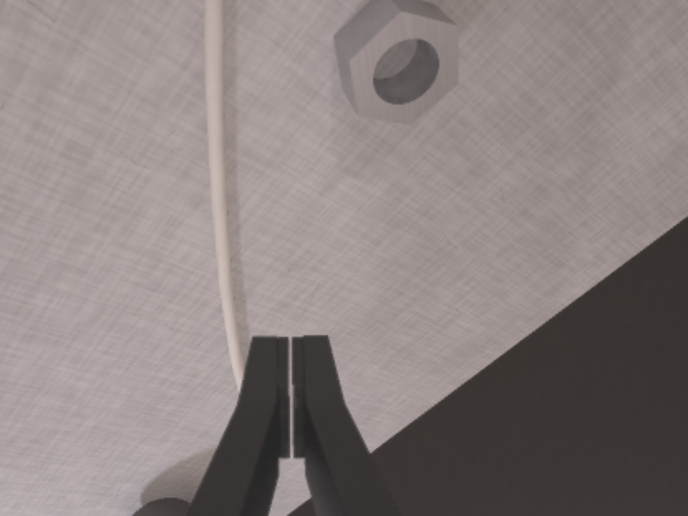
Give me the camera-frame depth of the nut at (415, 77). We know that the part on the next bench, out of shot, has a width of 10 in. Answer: ~7.1 in
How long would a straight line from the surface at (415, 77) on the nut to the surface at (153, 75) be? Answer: ~3.2 in
